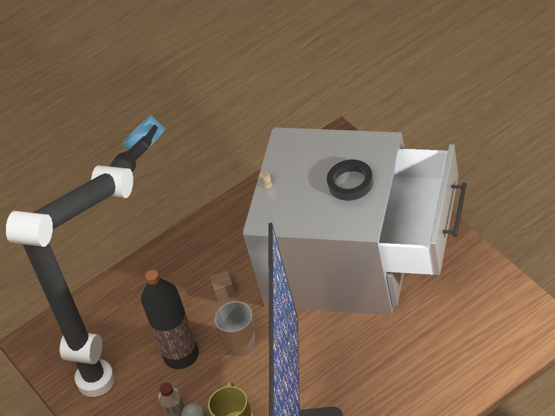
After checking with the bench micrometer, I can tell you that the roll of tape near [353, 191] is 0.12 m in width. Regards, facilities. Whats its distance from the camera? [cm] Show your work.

True span ≈ 12.0 cm, as given
Edges: (327, 180), (373, 180)
Apparent span = 373 − 327 = 46 px
Focal length ≈ 1670 px
Distance = focal length × true span / apparent span = 1670 × 12.0 / 46 = 435.7 cm
